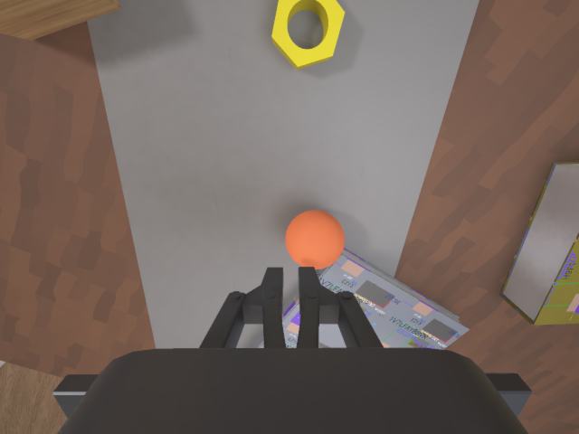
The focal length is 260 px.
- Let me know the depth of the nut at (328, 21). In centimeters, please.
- I'd estimate 12.5 cm.
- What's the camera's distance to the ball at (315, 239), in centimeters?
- Looks like 15.3 cm.
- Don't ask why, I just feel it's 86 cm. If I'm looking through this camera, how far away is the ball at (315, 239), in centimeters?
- The camera is 15.3 cm from the ball at (315, 239).
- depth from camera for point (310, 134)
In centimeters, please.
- Roughly 16.3 cm from the viewpoint.
